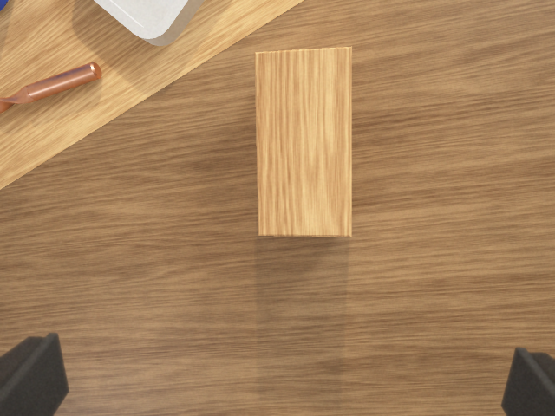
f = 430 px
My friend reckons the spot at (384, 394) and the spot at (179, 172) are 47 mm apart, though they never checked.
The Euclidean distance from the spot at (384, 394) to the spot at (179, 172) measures 230 mm.
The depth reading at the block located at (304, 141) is 252 mm.
